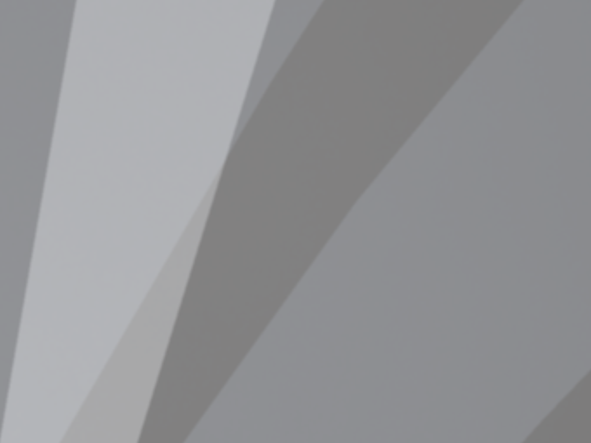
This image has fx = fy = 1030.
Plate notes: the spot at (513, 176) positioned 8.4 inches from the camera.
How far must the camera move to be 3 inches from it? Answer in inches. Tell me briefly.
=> It works out to 5.4 inches.
